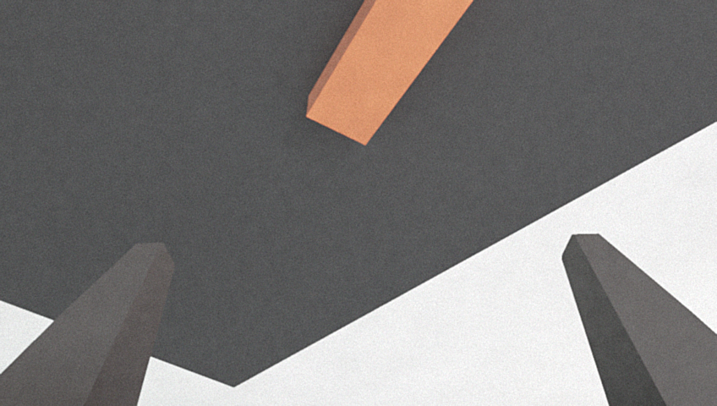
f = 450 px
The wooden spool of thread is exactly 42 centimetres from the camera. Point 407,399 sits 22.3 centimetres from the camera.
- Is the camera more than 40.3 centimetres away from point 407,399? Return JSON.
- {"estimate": false}
